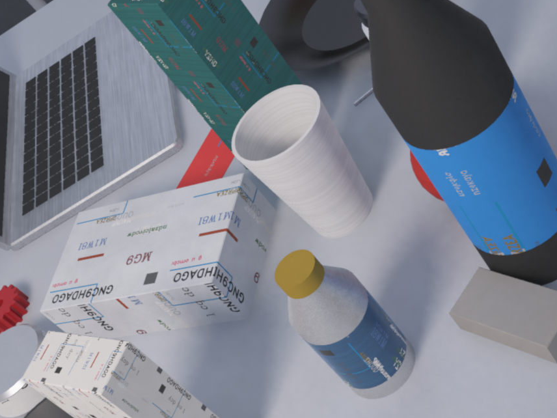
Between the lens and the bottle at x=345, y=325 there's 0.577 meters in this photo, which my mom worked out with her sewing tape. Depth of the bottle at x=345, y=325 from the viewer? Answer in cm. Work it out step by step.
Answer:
Distance = 57.7 cm (as stated)
Answer: 57.7 cm
